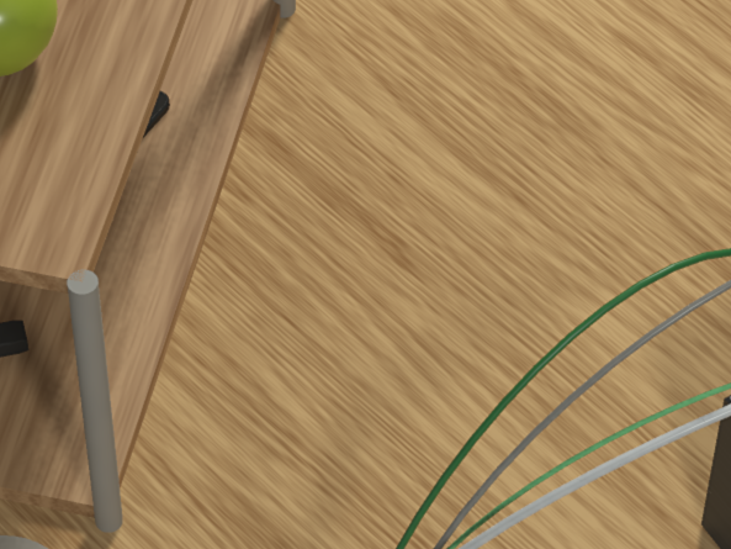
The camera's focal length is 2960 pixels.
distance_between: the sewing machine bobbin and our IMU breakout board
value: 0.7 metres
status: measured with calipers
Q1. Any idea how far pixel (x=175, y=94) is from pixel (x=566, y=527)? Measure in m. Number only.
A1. 0.42

